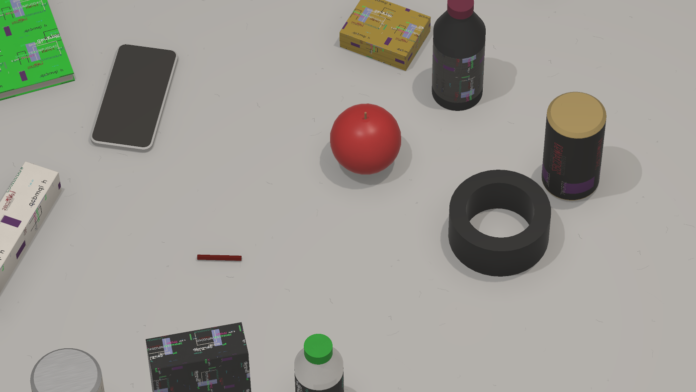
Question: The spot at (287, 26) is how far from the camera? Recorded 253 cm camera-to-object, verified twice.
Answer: The answer is 253 cm.

